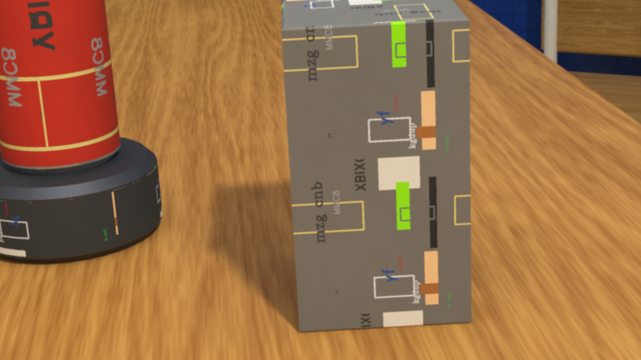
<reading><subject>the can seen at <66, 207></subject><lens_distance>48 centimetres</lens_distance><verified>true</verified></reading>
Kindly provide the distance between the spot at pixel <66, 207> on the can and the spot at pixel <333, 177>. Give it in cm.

Approx. 14.1cm

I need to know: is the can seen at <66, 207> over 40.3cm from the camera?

Yes

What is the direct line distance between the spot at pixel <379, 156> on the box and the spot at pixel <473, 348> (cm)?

Approx. 7.6cm

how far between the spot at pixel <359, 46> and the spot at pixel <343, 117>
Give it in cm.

Approx. 2.6cm

